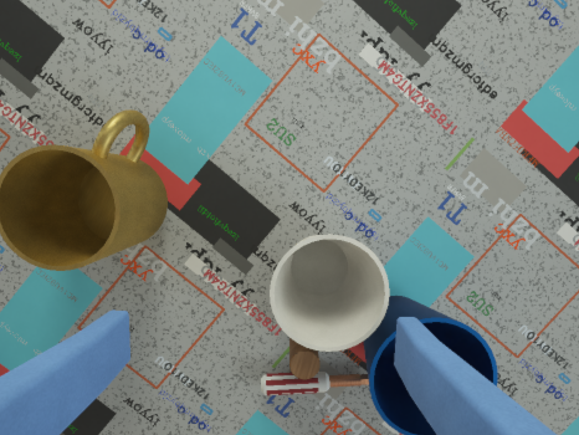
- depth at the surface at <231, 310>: 35 cm
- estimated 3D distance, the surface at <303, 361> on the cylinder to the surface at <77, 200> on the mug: 23 cm
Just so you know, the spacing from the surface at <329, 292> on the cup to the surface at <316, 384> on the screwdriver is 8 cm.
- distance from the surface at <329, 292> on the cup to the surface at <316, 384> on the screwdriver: 8 cm
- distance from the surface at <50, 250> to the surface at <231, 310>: 15 cm
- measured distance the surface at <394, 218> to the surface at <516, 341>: 16 cm
